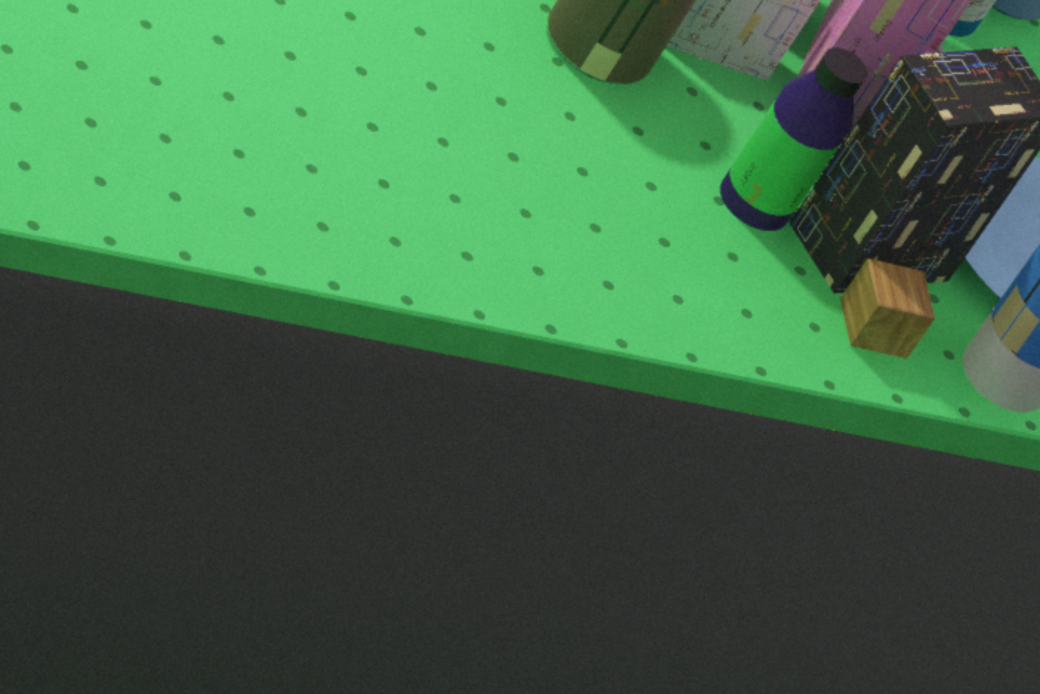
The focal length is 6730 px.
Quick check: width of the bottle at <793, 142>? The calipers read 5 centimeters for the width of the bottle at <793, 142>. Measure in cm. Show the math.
Real size = 5.0 cm (from the question)
No estimate is needed, so the answer is 5.0 cm.
